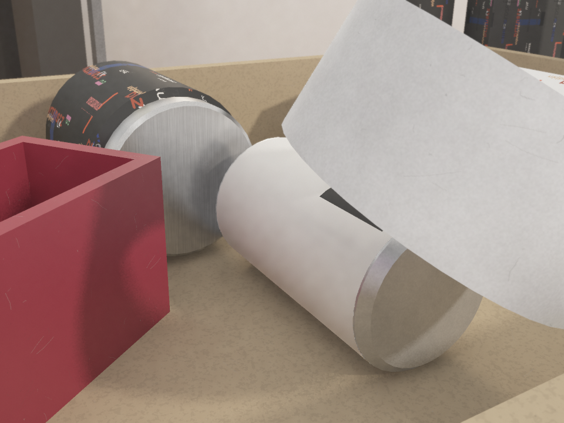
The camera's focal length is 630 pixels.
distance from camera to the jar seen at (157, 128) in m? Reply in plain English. The range from the camera to the jar seen at (157, 128) is 0.298 meters.
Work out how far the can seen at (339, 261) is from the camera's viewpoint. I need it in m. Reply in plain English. The can seen at (339, 261) is at a depth of 0.23 meters.
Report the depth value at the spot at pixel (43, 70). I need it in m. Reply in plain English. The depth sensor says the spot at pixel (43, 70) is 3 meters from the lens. The spot at pixel (43, 70) sits 3 meters from the camera.
